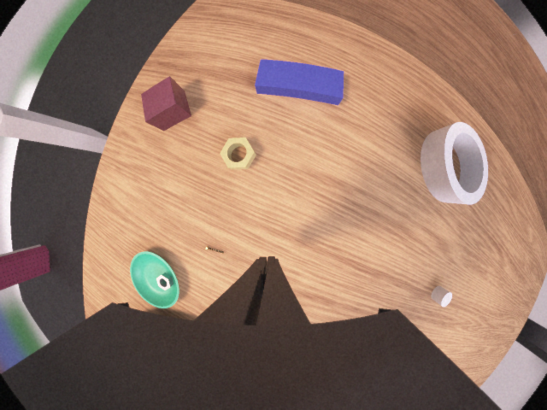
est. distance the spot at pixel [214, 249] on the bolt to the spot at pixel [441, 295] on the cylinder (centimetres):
33
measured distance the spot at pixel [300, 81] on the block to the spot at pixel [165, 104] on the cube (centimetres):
15
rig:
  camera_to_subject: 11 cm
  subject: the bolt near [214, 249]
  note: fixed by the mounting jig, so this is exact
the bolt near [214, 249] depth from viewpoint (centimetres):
11
